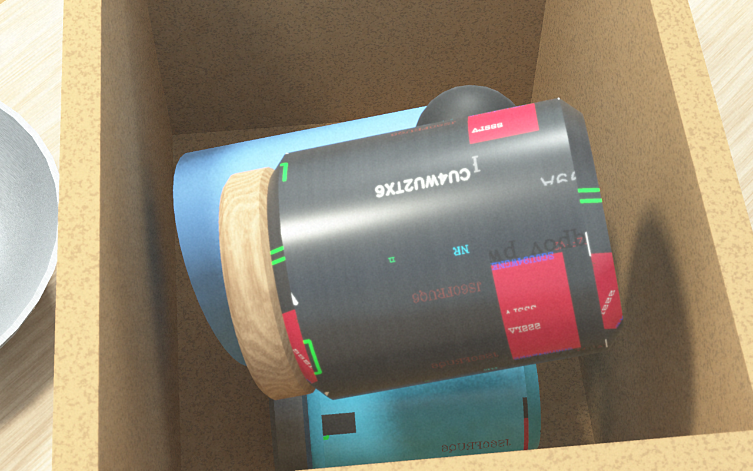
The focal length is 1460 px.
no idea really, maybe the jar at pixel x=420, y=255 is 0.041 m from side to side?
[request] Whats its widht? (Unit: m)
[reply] roughly 0.077 m
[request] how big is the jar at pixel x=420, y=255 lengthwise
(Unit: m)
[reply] roughly 0.111 m
